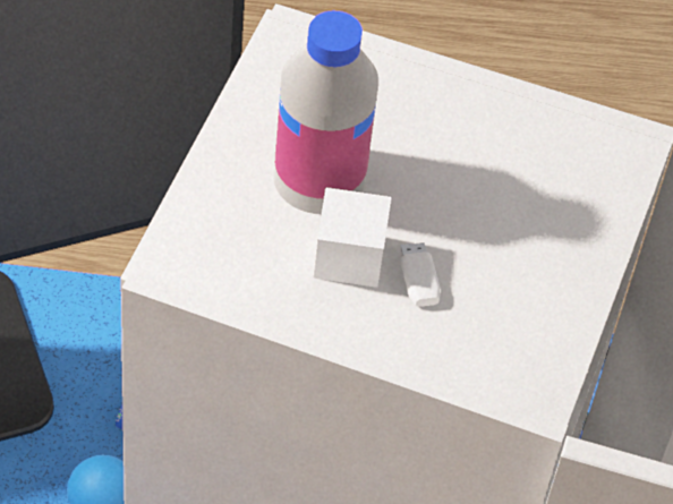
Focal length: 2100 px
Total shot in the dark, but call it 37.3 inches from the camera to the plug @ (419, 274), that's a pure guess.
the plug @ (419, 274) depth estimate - 47.3 inches
